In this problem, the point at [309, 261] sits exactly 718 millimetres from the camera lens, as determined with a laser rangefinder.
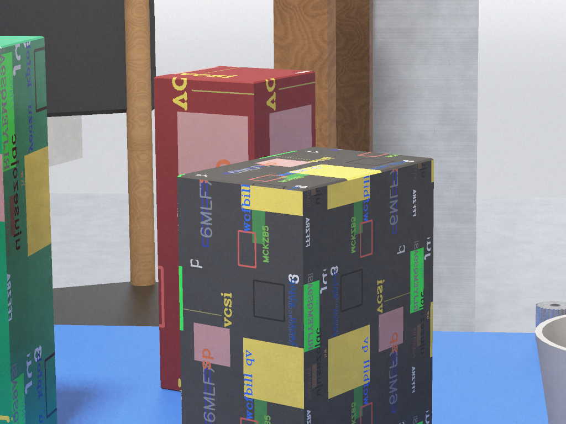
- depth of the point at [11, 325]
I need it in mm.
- 831 millimetres
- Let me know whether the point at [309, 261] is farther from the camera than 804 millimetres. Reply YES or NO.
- NO
